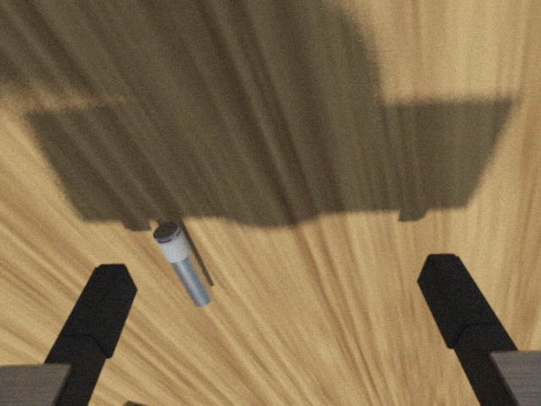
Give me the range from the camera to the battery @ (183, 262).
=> About 12.5 cm.
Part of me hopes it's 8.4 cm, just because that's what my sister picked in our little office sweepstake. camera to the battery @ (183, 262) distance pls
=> About 12.5 cm.
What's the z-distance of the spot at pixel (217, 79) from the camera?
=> About 9.2 cm.
